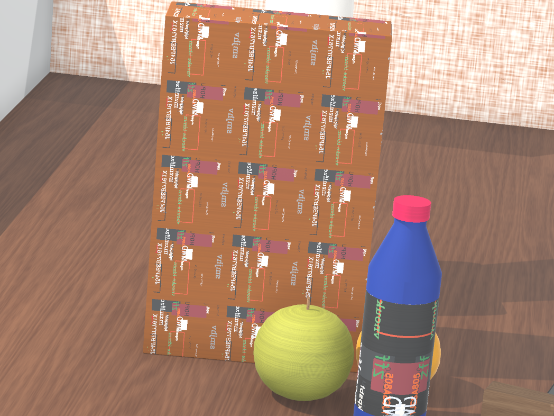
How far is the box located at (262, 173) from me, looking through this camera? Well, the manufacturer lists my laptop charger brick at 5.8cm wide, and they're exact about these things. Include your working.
Physical size ≈ 18.8 cm
Endpoints: (154, 176), (375, 197)
Apparent size = √((375 − 154)² + (197 − 176)²) = 222 px
Focal length ≈ 2140 px
Depth = focal length × physical size ÷ apparent size = 2140 × 18.8 ÷ 222 = 181.2 cm
